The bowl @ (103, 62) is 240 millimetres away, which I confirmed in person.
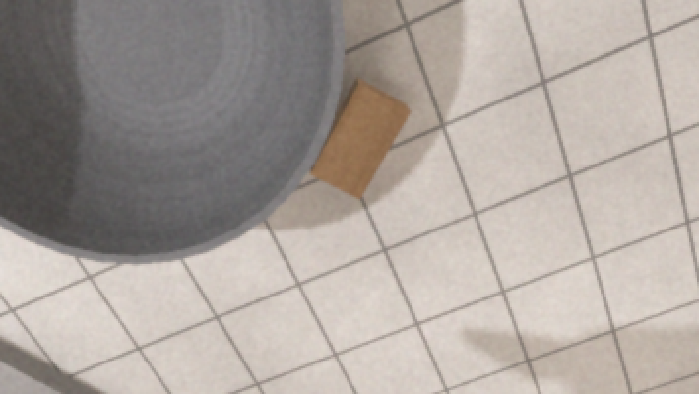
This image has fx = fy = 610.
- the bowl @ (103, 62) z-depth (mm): 240
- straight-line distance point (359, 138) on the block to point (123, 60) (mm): 97
